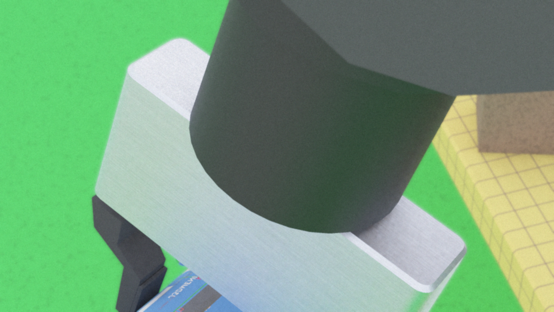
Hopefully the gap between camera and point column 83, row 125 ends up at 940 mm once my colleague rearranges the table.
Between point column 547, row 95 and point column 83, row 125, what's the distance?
~1302 mm
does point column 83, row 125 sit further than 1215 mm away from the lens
yes
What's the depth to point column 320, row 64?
~250 mm
